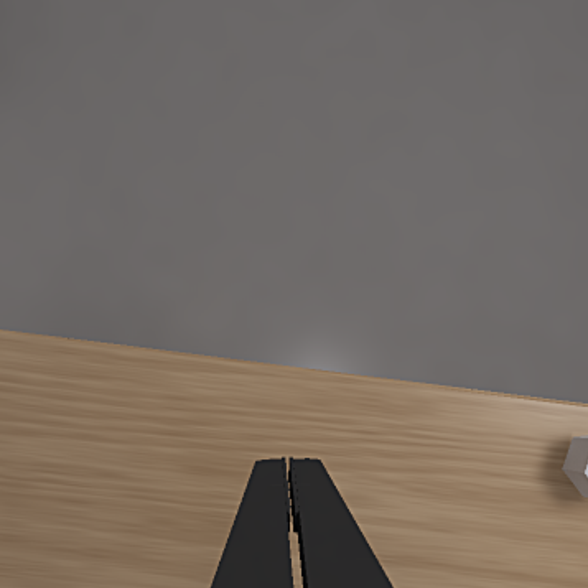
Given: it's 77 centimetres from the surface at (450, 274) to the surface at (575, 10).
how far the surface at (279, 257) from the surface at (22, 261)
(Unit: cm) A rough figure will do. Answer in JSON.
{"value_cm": 56}

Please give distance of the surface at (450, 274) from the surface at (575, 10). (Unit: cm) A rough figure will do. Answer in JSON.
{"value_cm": 77}

